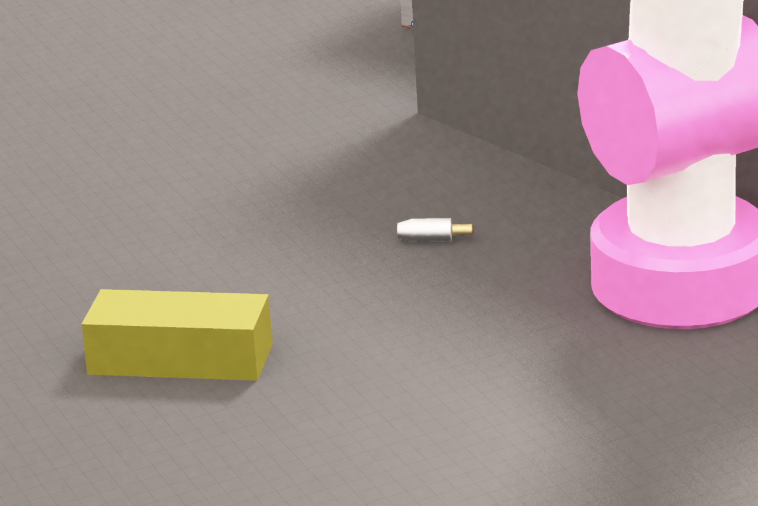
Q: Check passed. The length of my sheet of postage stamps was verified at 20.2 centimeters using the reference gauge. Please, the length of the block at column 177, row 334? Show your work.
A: Distance ~ 118.5 cm
Edge pixels: (82, 331), (271, 337)
Size in the image = sqrt((271 - 82)**2 + (337 - 331)**2) = 189 px
Focal length ~ 2660 px
True size = distance * size in the image / focal length = 118.5 * 189 / 2660 = 8.4 cm
